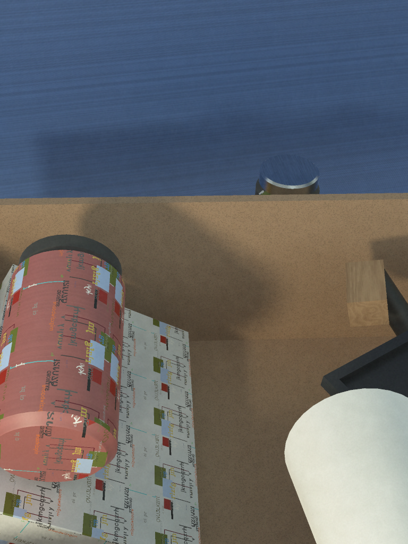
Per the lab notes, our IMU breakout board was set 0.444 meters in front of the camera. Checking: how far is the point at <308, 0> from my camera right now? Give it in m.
0.814 meters
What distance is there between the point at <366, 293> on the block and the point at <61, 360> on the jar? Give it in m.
0.251 meters
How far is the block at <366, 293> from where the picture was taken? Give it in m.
0.599 meters
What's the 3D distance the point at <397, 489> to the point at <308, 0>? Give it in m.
0.578 meters
